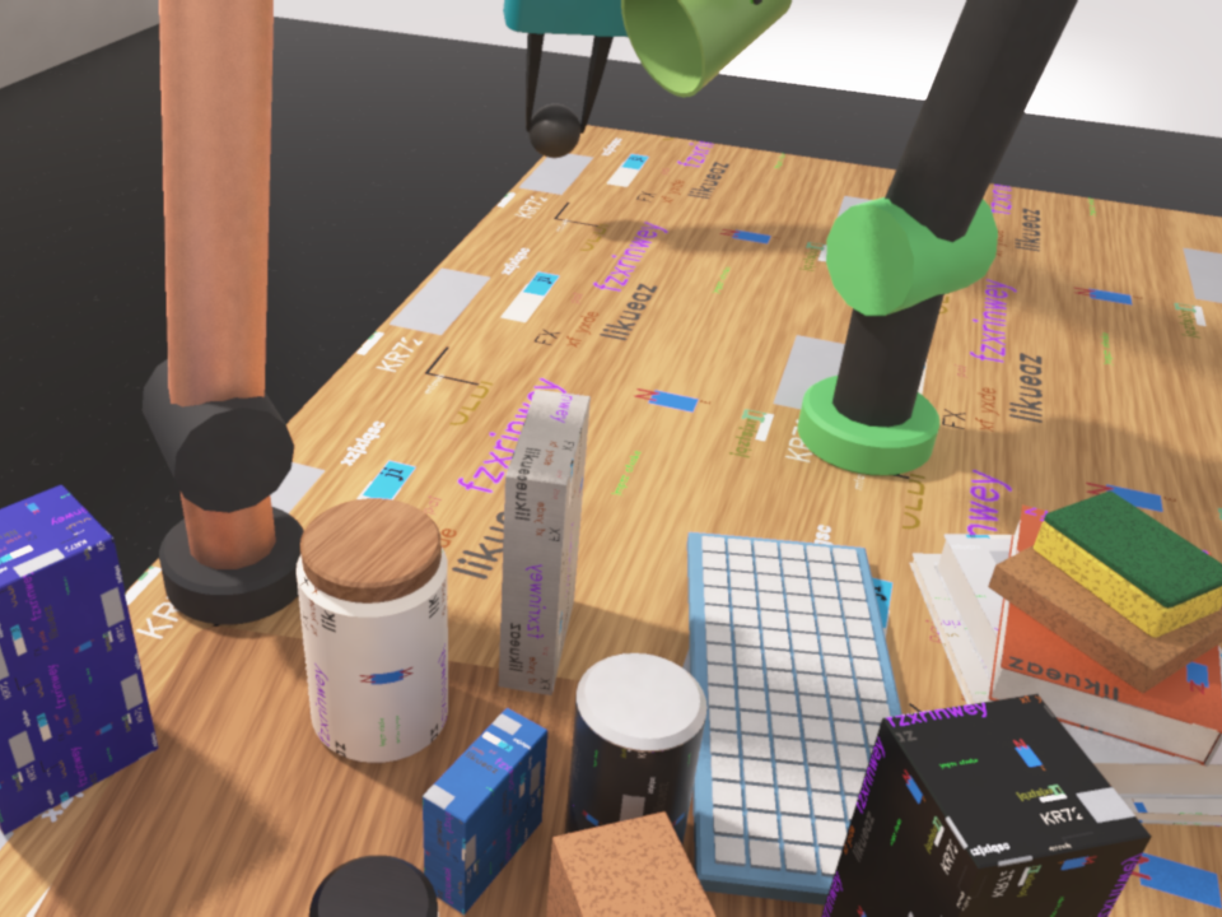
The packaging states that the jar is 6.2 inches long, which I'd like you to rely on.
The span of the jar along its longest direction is 6.2 inches.
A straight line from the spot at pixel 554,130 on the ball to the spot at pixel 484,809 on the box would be 32.6 inches long.
